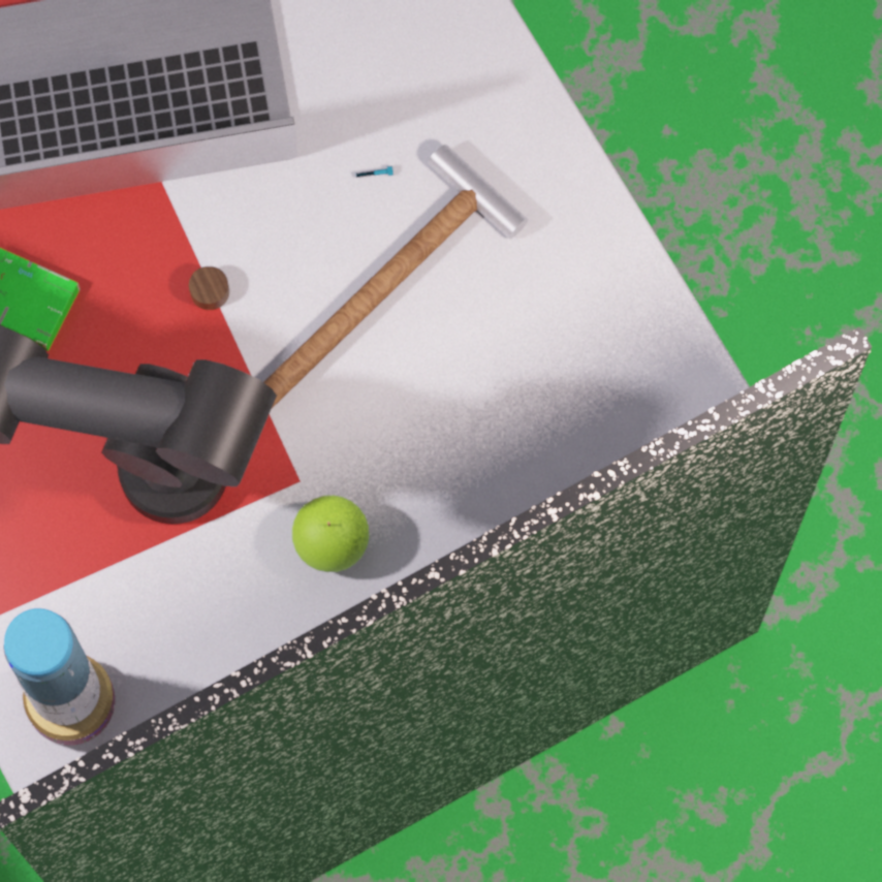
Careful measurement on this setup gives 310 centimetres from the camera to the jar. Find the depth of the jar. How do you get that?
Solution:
Distance = 310.0 cm, as given
There's nothing to calculate: the depth is 310.0 cm.
